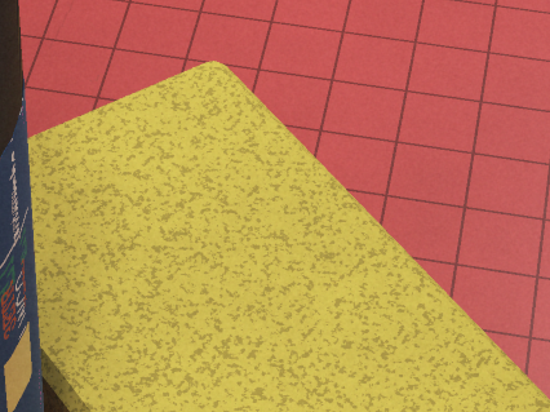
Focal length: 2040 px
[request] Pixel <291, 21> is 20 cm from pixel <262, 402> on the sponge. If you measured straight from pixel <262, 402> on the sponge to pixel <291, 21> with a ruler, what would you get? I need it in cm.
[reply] 20 cm
